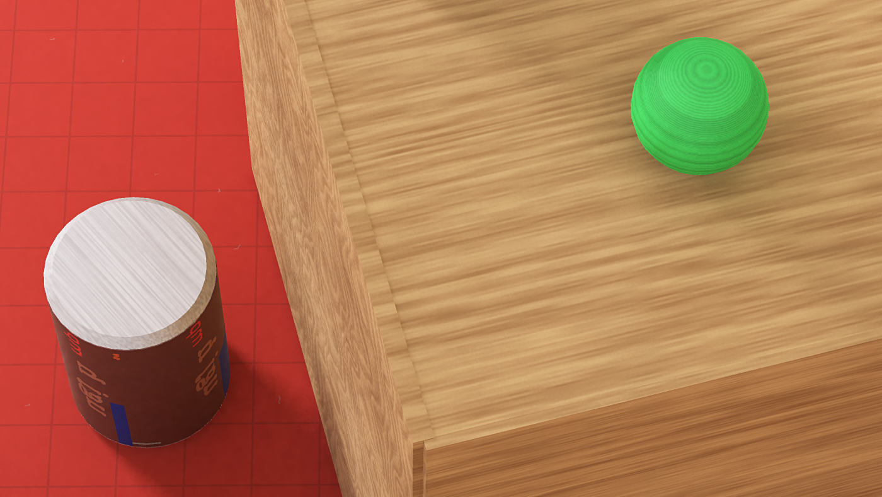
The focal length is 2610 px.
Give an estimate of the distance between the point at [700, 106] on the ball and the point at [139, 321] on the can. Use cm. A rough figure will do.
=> 33
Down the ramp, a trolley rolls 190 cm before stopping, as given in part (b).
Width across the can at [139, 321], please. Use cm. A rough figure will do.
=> 7
